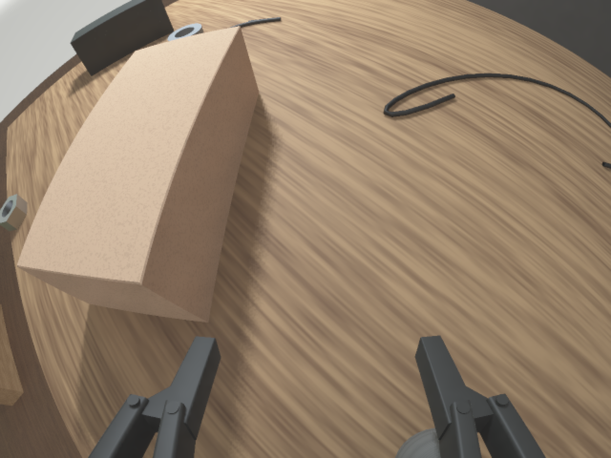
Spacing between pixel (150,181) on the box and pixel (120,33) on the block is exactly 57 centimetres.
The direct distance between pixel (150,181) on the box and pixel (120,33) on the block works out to 57 centimetres.
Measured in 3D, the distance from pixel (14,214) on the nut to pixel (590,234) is 76 centimetres.
